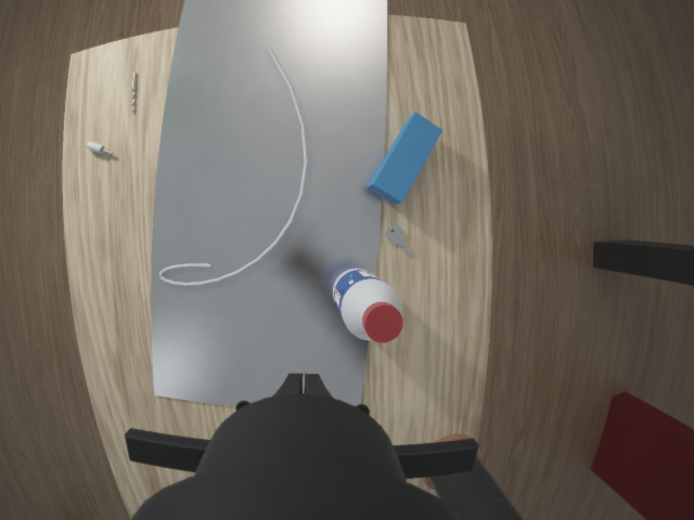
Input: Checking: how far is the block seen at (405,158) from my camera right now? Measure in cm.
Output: About 37 cm
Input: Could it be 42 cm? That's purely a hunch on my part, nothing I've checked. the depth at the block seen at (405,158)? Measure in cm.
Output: About 37 cm
